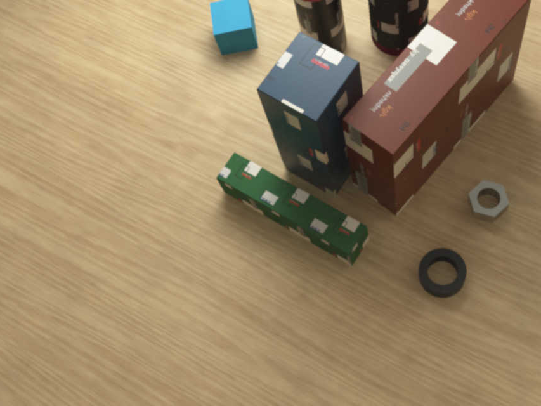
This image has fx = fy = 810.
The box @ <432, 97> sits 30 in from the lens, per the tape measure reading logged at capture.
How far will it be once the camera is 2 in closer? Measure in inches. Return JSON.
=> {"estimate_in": 28}
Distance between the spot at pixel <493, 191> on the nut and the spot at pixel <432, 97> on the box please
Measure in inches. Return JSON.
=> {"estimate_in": 6.7}
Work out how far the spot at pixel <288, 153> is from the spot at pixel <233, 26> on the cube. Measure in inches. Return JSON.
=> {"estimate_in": 7.6}
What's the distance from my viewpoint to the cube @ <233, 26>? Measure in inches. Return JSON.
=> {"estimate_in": 38.1}
